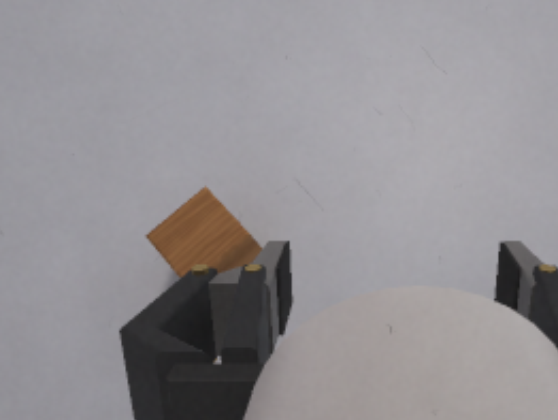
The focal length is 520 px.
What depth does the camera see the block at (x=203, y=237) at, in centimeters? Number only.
21.9

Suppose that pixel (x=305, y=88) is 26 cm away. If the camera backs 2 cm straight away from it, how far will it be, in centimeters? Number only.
28

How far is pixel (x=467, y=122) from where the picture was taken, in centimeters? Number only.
23.1

